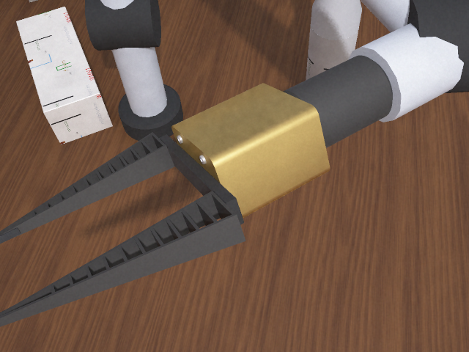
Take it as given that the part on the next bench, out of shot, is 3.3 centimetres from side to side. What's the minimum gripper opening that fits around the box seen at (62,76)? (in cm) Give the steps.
Distance from the camera ~ 67.8 cm
Edge pixels: (35, 85), (88, 64)
Apparent span = sqrt((88 - 35)**2 + (85 - 64)**2) = 57 px
Focal length ~ 510 px
Physical span = distance from the camera * apparent span / focal length = 67.8 * 57 / 510 = 7.6 cm
